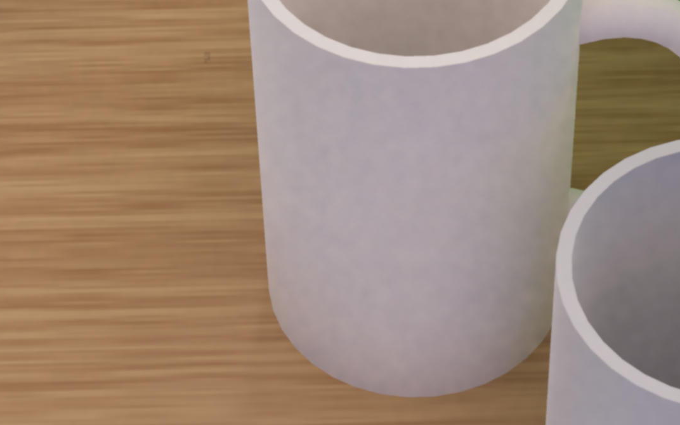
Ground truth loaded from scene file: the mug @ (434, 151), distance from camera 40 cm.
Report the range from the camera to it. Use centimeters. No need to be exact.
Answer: 40 cm
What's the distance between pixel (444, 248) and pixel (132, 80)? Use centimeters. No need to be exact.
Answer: roughly 10 cm
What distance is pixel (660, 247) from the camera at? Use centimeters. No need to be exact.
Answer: roughly 41 cm
